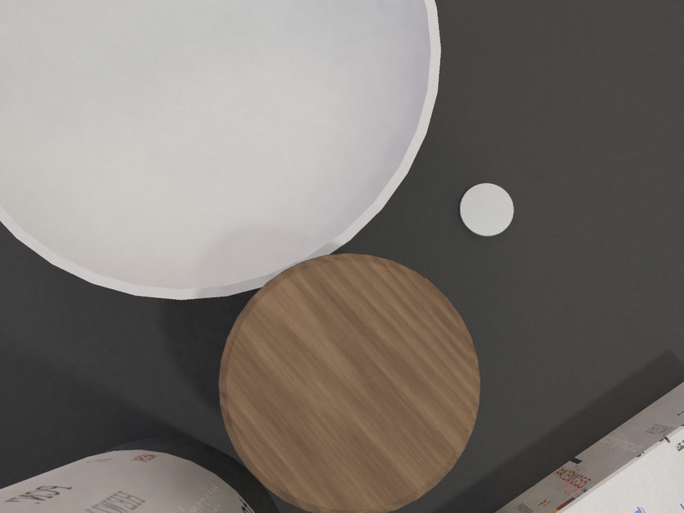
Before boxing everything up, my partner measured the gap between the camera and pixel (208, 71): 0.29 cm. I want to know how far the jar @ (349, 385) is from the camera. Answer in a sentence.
Its depth is about 0.182 metres.
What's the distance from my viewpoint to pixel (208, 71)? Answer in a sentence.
0.29 cm can't be right. It looks like about 0.288 metres.
